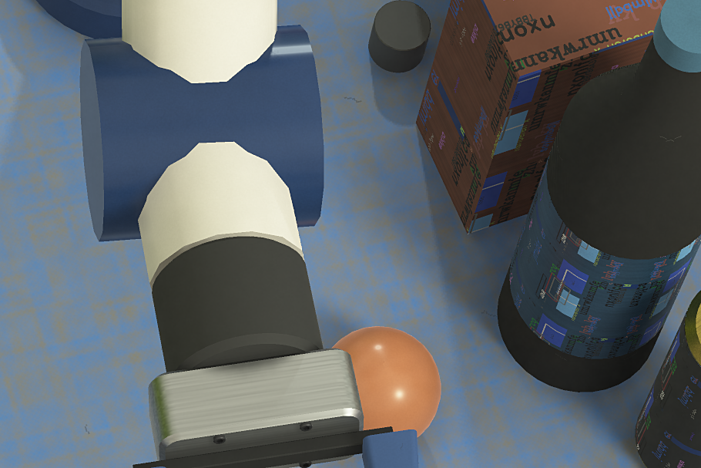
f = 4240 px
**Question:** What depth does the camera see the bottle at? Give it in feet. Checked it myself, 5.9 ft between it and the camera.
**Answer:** 5.9 ft, going by the figure you gave.

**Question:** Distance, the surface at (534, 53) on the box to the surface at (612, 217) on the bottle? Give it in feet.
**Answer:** 0.3 ft

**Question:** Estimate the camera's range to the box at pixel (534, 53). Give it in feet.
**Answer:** 6.1 ft from the camera.

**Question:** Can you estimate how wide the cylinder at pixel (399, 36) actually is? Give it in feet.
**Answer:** 0.1 ft

